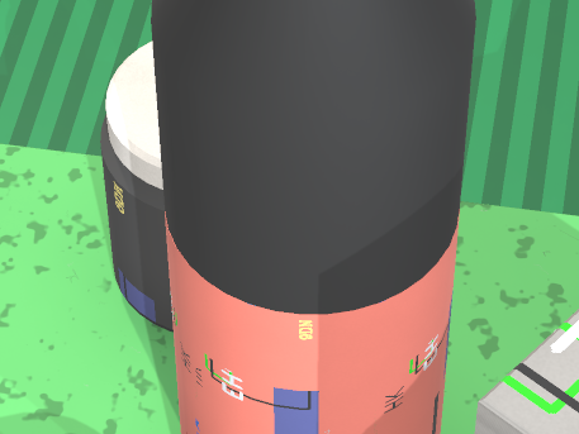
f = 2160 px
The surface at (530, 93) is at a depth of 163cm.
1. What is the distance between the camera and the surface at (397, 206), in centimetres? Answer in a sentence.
The depth is 52.6cm.
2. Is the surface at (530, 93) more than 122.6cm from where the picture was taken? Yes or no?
yes
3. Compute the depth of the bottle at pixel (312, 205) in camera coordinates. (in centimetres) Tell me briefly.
51.7cm.
